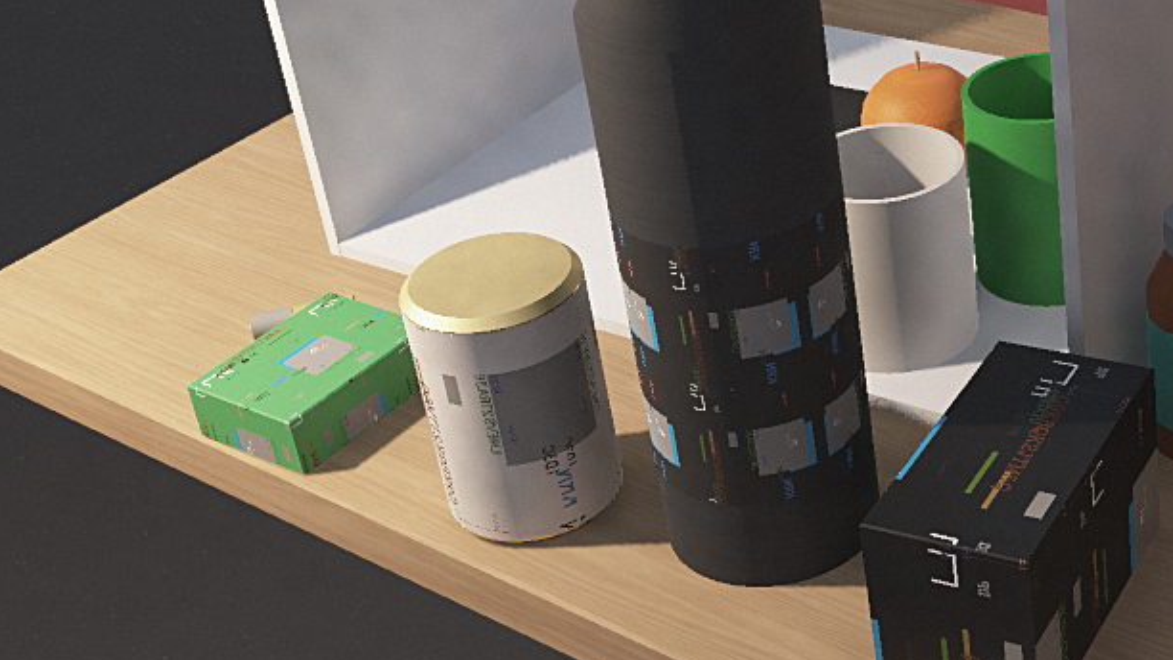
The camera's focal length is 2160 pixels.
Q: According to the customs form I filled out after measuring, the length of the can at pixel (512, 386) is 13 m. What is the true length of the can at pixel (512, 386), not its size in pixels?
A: Roughly 12.6 centimetres. The 13 m figure must have the wrong number or unit.
